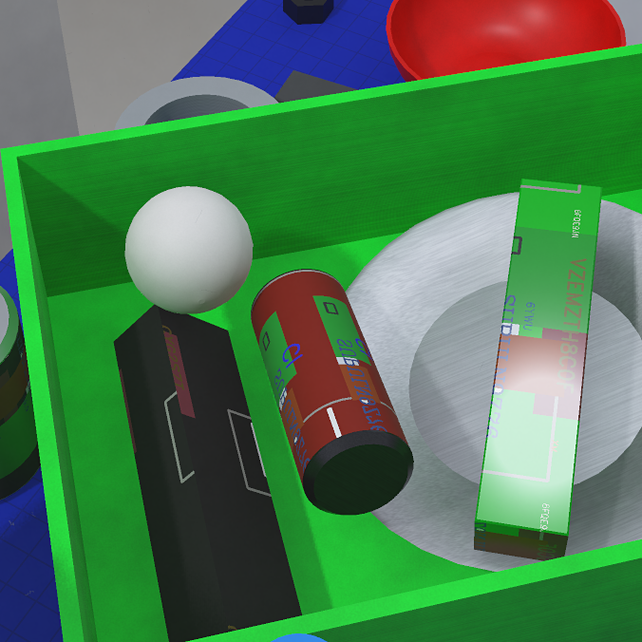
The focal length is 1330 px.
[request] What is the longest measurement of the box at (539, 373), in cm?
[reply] 19.4
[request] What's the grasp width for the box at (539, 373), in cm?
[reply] 4.2
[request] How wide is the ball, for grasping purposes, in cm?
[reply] 6.4
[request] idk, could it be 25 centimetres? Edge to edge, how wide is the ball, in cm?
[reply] 6.4
